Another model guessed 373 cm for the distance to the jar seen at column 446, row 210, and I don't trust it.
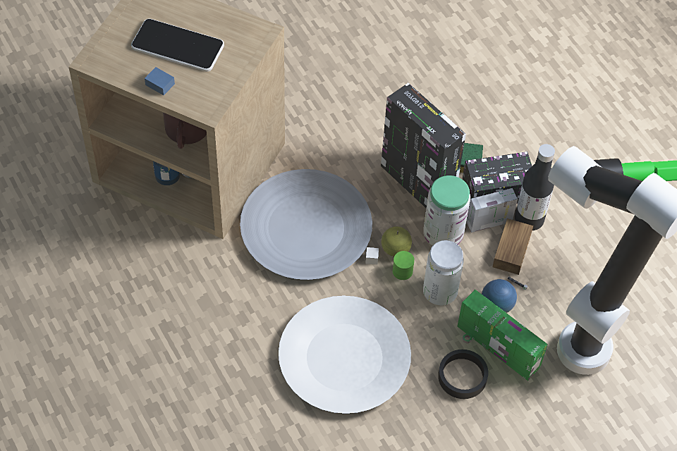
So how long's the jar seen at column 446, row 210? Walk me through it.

Depth ≈ 273.6 cm
Endpoints: (443, 239), (452, 175)
Size in pixels = √((452 - 443)² + (239 - 175)²) = 65 px
Focal length ≈ 1420 px
Actual size = depth · size in pixels / focal length = 273.6 · 65 / 1420 = 12.5 cm
